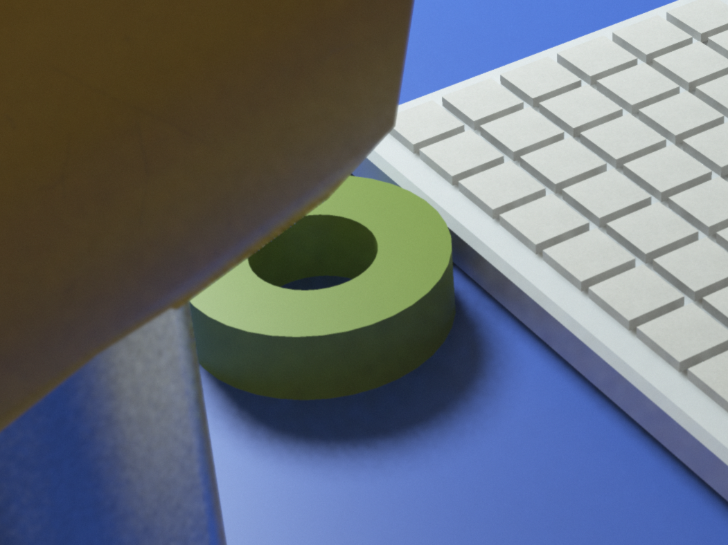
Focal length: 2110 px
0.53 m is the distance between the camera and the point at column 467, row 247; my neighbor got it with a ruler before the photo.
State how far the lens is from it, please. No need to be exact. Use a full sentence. The camera is separated from the point at column 467, row 247 by 0.53 m.
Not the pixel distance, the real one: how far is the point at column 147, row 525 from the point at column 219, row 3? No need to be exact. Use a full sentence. Taking depth into account, the point at column 147, row 525 and the point at column 219, row 3 are 0.07 m apart.
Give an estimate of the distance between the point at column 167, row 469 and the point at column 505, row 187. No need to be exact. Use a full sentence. As the crow flies, the point at column 167, row 469 to the point at column 505, row 187 is 0.27 m.
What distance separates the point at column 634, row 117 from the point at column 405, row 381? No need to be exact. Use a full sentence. Measured point to point, the point at column 634, row 117 and the point at column 405, row 381 are 0.11 m apart.
